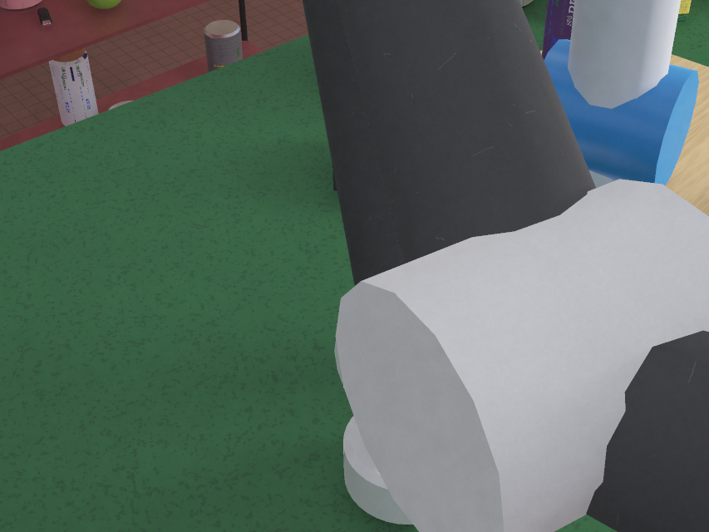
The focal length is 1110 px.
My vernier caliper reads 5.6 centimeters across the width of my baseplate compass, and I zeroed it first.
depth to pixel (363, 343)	19.8 centimeters
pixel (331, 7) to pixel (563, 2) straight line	42.4 centimeters
